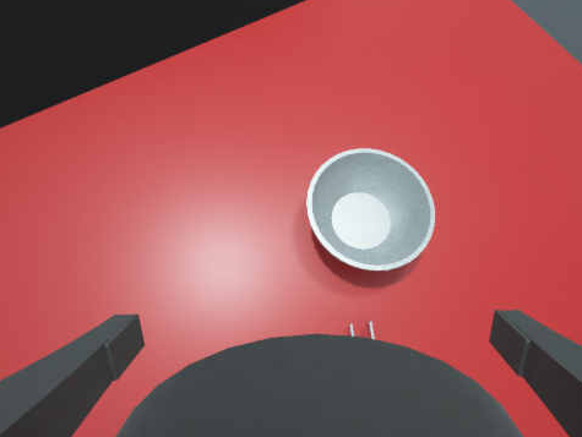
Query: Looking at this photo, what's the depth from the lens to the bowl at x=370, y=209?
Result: 9.1 in
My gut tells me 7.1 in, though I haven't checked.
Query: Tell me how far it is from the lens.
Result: 9.1 in
